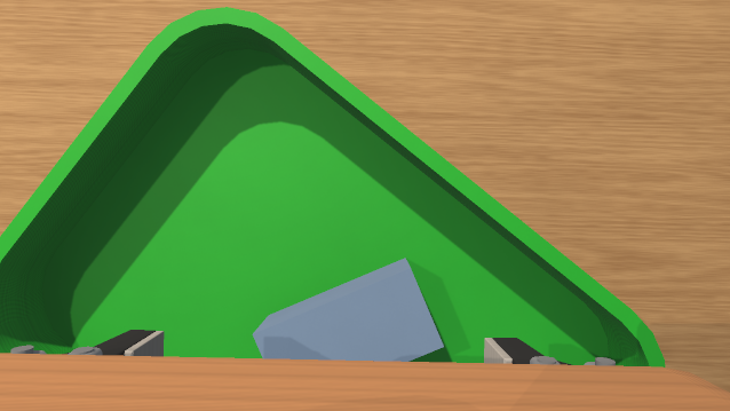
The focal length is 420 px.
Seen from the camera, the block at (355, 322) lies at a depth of 19 centimeters.
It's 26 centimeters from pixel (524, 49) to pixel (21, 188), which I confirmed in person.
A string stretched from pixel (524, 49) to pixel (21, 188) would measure 26 centimeters.
